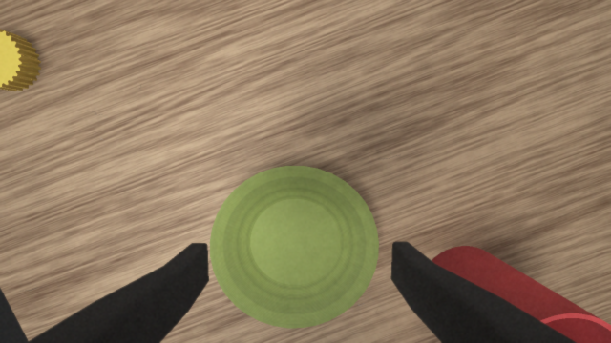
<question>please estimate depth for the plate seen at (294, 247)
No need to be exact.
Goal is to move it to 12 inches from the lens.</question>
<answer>11 inches.</answer>
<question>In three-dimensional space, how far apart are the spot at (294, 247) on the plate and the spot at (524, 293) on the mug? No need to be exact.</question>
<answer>7 inches.</answer>
